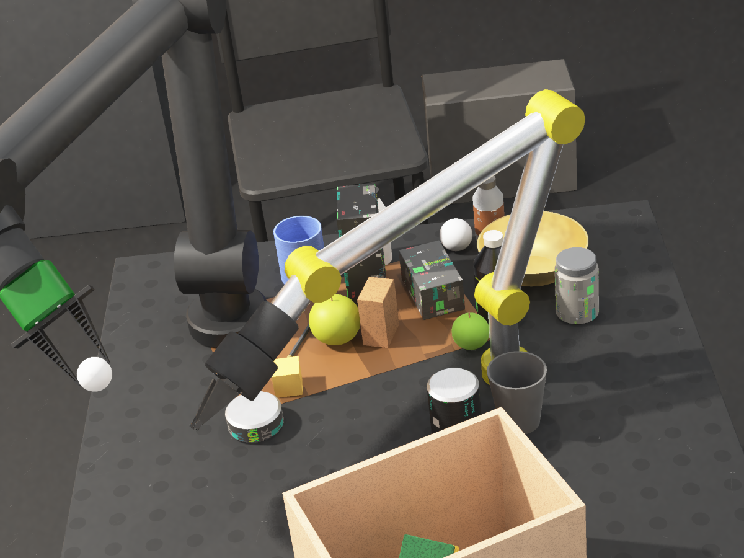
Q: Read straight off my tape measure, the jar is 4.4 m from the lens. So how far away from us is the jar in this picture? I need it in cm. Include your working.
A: Distance from the camera ≈ 440.0 cm (from the question)
There's nothing to calculate: the depth is 440.0 cm.
